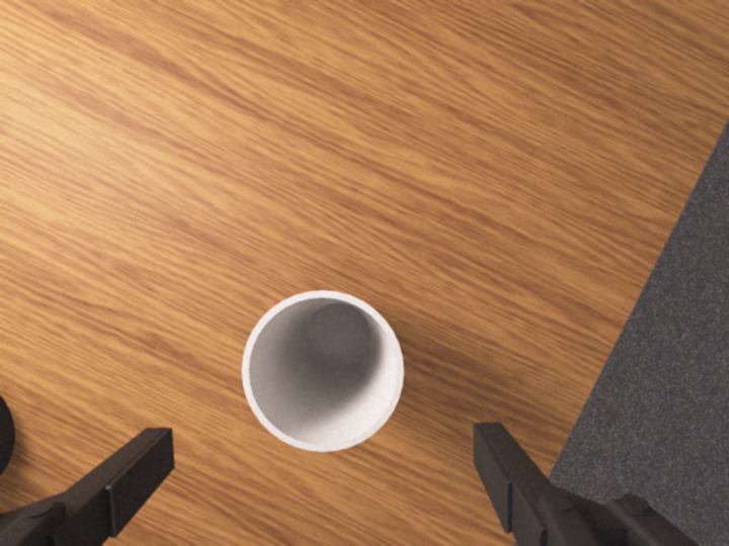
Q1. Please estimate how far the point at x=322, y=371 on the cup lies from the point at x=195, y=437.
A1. 0.106m

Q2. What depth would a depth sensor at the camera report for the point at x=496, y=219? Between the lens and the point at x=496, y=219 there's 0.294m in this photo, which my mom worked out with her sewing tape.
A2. 0.294m

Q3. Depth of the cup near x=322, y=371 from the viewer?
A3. 0.279m

